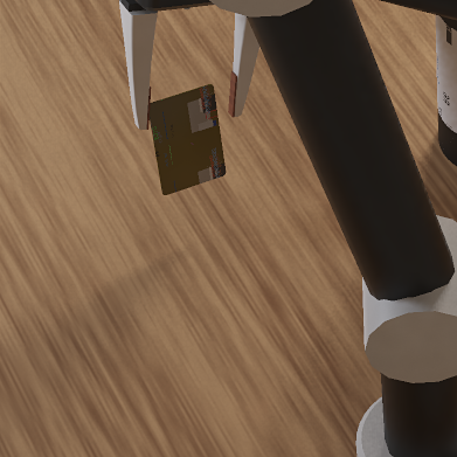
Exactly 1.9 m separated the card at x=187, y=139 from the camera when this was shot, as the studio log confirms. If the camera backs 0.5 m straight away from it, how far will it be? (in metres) 2.4
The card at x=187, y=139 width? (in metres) 0.06
